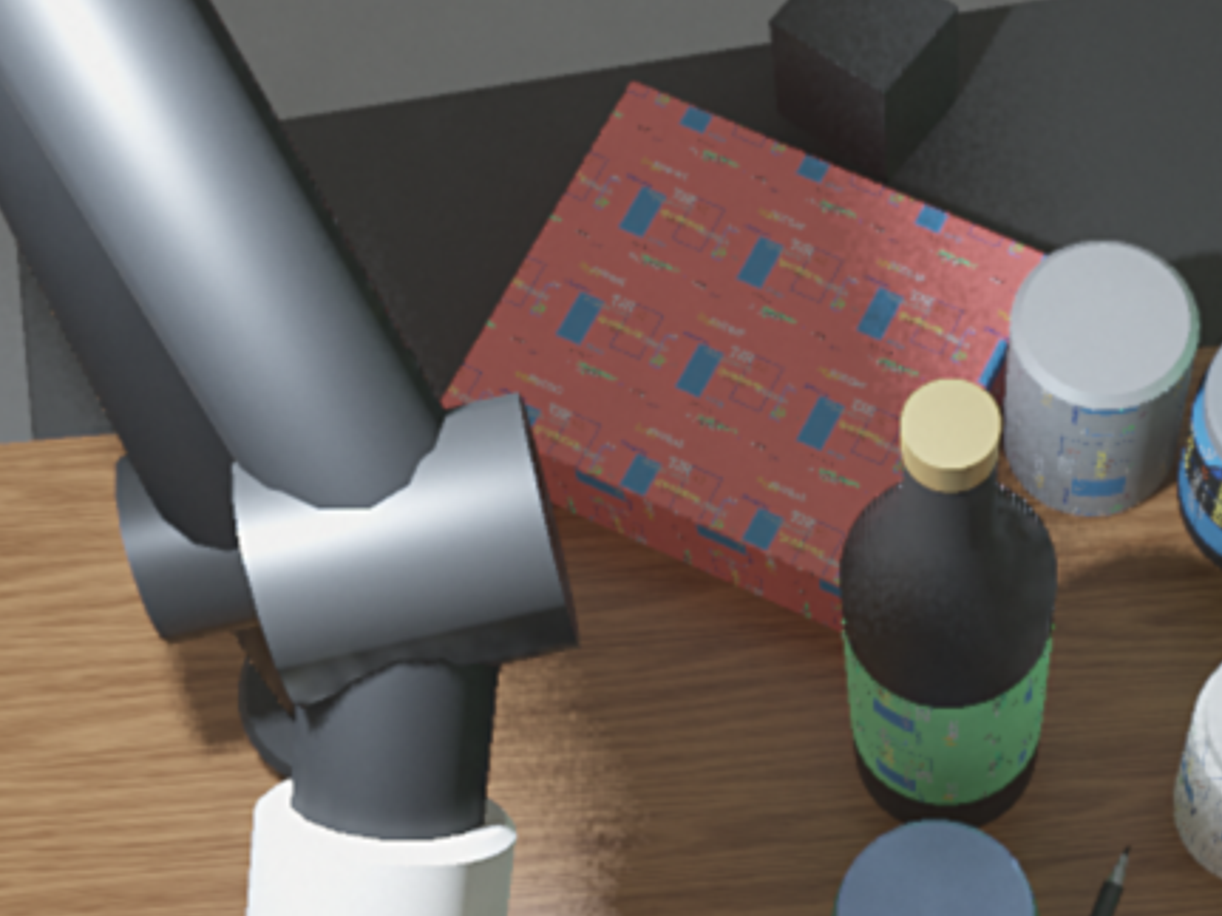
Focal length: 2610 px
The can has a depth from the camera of 1.01 meters.
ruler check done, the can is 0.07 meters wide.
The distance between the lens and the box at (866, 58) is 1.11 meters.
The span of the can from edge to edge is 0.07 meters.
